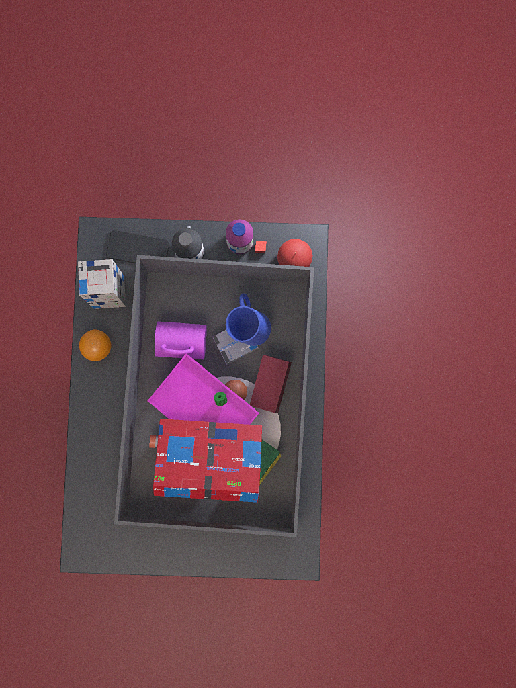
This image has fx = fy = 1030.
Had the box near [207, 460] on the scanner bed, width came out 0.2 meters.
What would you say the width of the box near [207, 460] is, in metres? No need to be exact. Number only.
0.2
